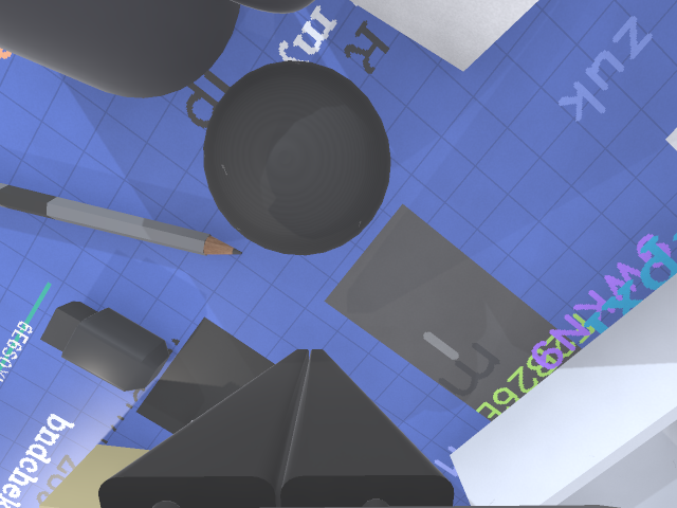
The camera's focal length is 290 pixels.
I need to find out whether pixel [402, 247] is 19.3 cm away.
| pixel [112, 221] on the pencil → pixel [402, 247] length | 11.9 cm |
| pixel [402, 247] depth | 12.9 cm |
